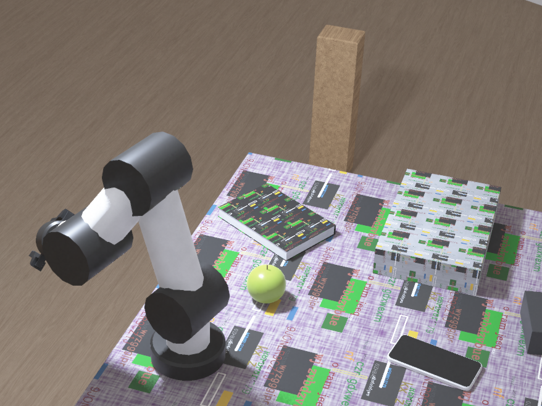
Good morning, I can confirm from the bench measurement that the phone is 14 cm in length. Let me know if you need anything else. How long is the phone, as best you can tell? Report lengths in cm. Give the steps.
Actual size ≈ 14.0 cm (given)
So the length is 14.0 cm.
